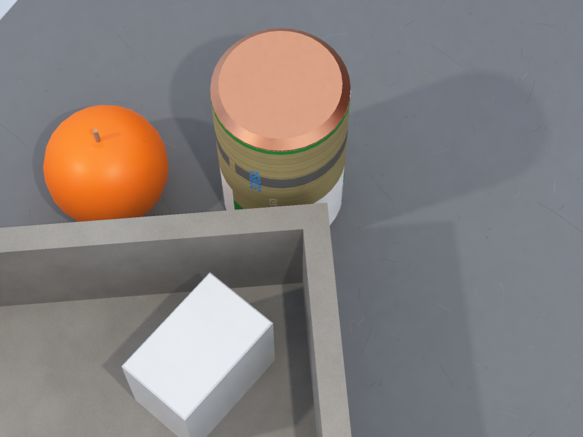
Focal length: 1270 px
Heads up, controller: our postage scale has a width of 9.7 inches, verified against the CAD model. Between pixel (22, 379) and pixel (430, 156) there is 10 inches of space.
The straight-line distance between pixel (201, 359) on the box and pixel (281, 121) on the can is 4.7 inches.
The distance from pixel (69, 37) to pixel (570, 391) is 13.8 inches.
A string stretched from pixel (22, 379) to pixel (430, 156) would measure 10 inches.
